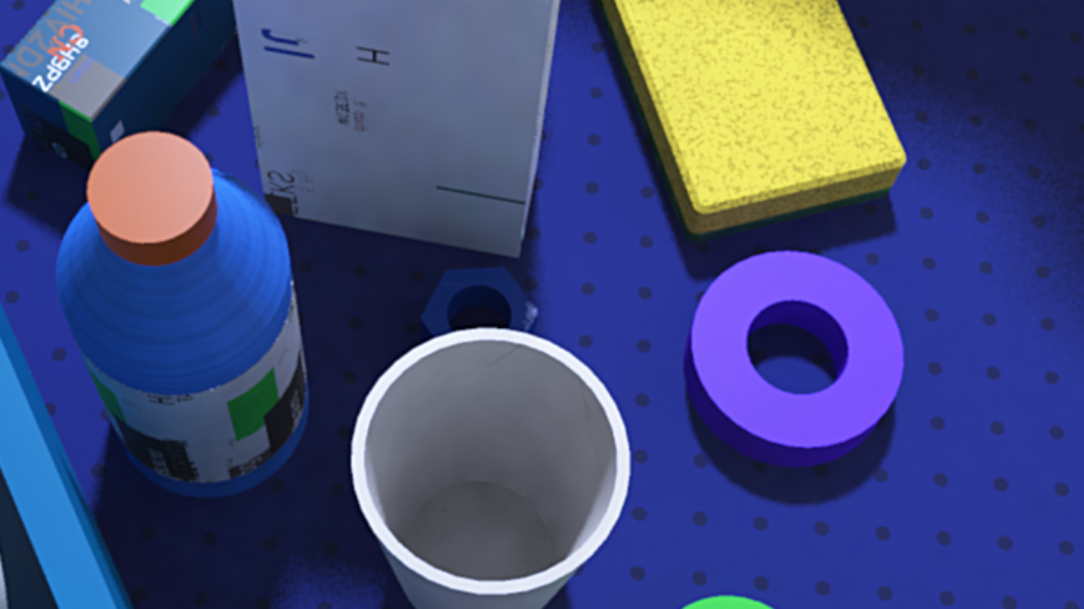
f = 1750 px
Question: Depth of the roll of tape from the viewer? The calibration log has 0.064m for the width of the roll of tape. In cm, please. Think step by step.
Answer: Physical size = 6.4 cm (as stated)
Edge pixels: (694, 320), (892, 399)
Size in pixels = sqrt((892 - 694)^2 + (399 - 320)^2) = 213 px
Depth = focal length * physical size / size in pixels = 1750 * 6.4 / 213 = 52.6 cm
